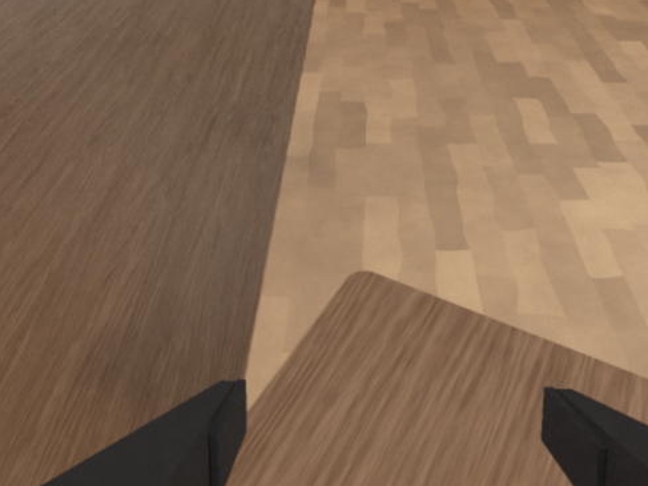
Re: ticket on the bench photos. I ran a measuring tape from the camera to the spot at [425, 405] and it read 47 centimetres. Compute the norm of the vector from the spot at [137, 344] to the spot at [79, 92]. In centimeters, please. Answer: About 170.8 cm
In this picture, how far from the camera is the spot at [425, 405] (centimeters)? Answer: 47 cm
